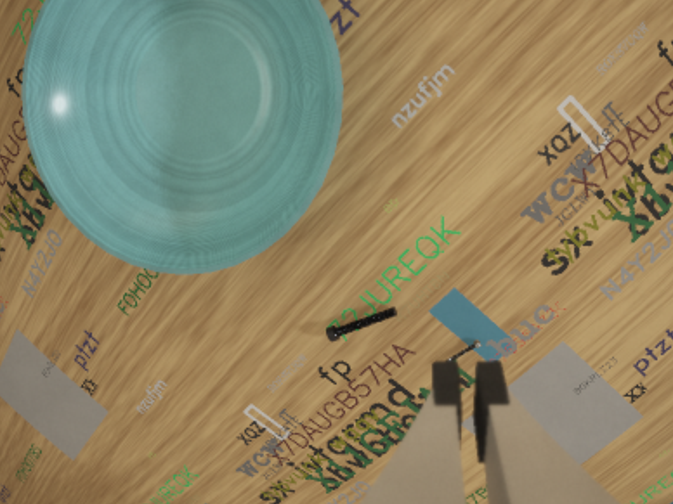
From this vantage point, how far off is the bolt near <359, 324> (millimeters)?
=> 310 millimeters
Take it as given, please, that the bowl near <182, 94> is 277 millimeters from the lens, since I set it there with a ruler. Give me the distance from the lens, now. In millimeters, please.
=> 277 millimeters
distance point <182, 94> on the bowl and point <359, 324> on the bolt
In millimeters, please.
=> 163 millimeters
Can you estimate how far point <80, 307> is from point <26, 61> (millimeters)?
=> 172 millimeters
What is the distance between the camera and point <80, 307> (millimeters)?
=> 345 millimeters
